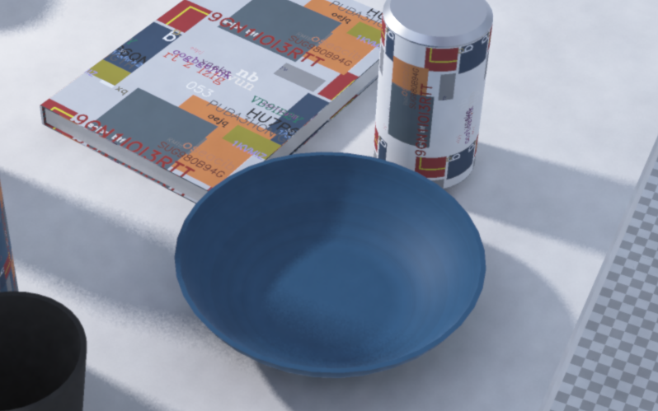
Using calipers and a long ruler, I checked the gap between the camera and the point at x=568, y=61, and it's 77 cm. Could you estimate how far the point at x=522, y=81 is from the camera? Roughly 76 cm
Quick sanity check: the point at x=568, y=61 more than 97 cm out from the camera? No
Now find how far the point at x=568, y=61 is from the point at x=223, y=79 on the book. Roughly 18 cm
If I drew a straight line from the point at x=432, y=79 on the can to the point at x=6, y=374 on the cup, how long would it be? Roughly 22 cm
